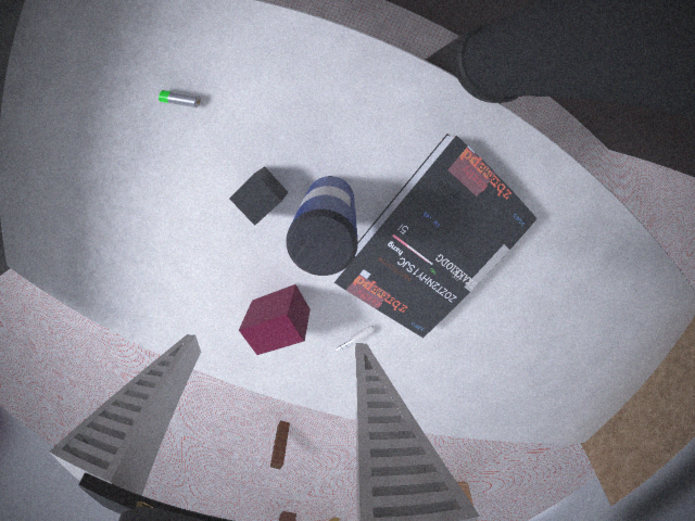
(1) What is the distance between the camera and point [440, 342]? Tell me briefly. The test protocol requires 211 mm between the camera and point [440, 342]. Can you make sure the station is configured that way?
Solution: 439 mm.
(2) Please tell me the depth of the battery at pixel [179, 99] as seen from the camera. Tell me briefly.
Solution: Around 278 mm.
